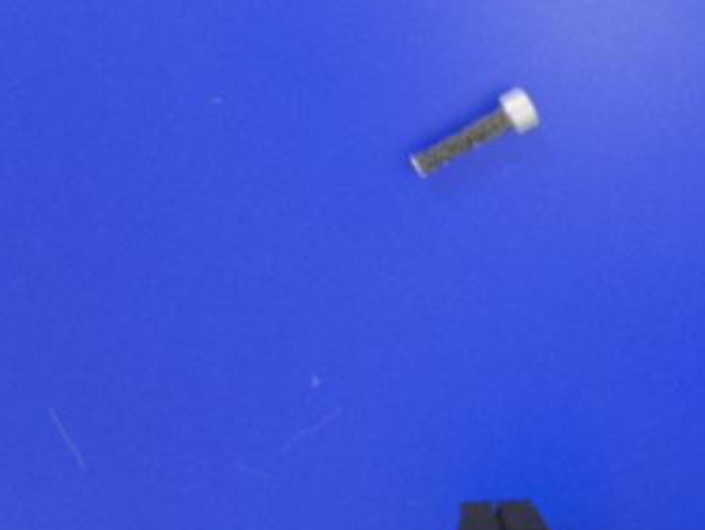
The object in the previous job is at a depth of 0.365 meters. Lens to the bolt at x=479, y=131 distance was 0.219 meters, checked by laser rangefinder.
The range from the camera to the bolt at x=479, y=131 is 0.219 meters.
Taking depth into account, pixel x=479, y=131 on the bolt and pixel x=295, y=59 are 0.076 meters apart.
